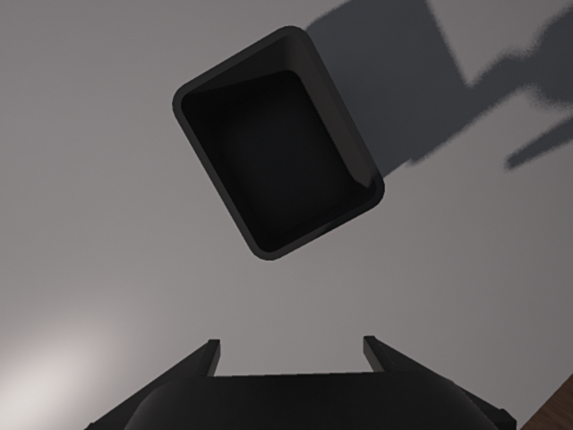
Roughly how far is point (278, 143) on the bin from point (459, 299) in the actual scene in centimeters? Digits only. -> 21.2
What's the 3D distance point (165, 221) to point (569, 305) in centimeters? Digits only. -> 36.8
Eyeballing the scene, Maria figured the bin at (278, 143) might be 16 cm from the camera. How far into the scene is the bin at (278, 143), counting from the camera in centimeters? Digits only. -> 23.8
